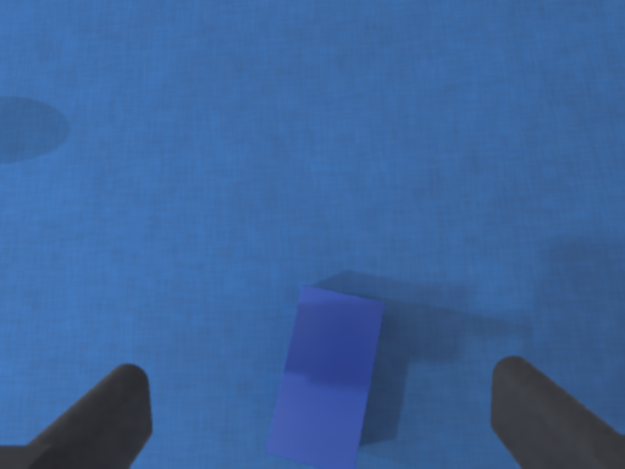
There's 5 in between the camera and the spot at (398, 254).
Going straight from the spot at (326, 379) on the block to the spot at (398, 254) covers 2 in.
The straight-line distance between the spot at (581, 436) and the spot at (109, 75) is 7 in.
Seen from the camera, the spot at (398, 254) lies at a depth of 5 in.
